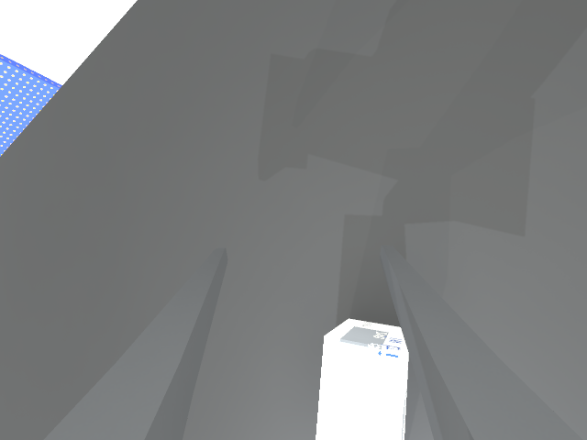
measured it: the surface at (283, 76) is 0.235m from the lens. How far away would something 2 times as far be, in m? 0.47m
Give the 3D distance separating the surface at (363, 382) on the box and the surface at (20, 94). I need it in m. 1.752m
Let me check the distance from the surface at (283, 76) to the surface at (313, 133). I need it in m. 0.054m
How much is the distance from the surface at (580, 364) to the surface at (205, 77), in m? 0.305m
